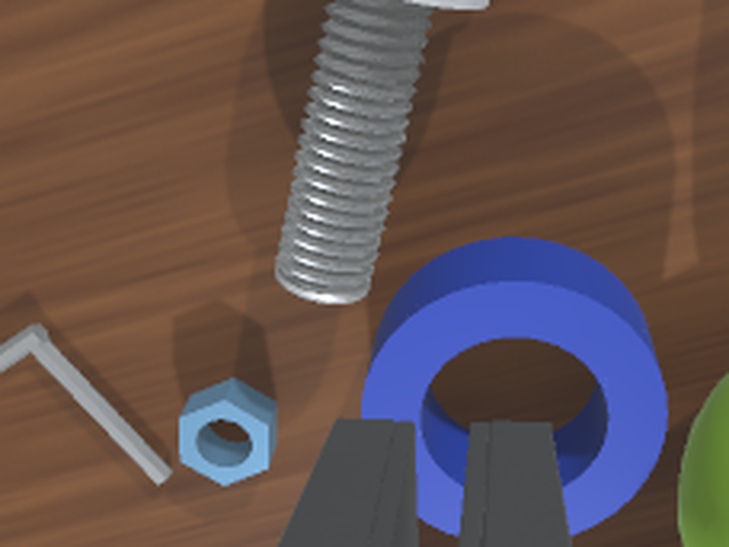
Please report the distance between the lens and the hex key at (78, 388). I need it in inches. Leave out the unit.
8.1
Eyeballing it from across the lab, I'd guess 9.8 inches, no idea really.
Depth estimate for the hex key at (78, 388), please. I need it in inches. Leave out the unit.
8.1
